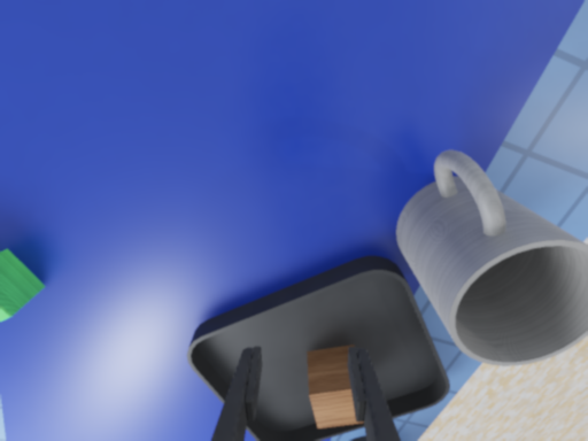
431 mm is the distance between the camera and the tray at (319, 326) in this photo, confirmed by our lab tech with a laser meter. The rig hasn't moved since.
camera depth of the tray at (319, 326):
431 mm.
